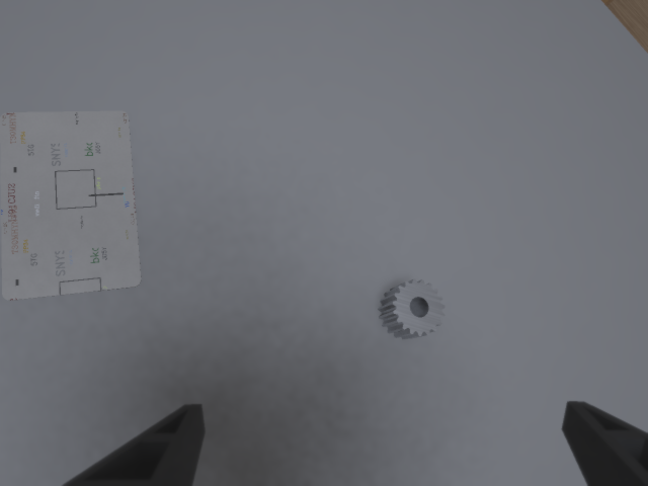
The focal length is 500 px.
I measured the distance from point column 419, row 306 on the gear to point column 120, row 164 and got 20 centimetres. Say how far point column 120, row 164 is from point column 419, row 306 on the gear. 20 centimetres
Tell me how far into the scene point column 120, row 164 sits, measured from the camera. 29.7 centimetres
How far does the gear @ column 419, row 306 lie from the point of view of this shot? 30.9 centimetres
